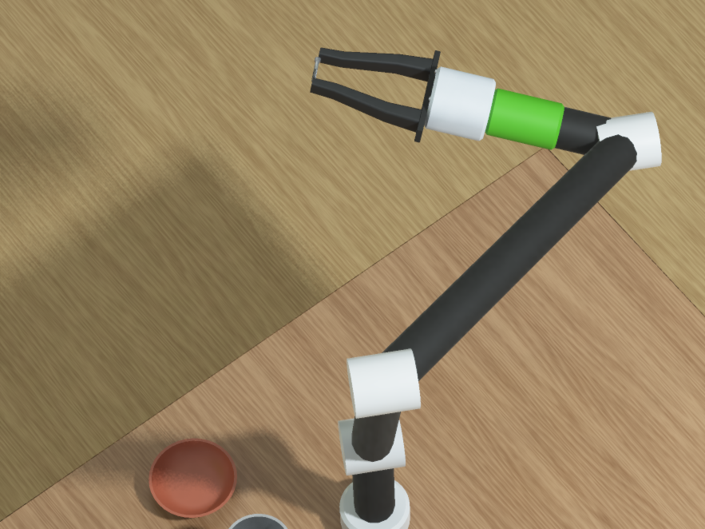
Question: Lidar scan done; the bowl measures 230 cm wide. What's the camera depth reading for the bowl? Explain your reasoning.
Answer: 230 cm can't be right, so I'll go by the picture.
Physical size ≈ 9.2 cm
Endpoints: (148, 477), (236, 477)
Apparent size = 236 - 148 = 88 px
Focal length ≈ 4070 px
Depth = focal length * physical size / apparent size = 4070 * 9.2 / 88 = 425.5 cm
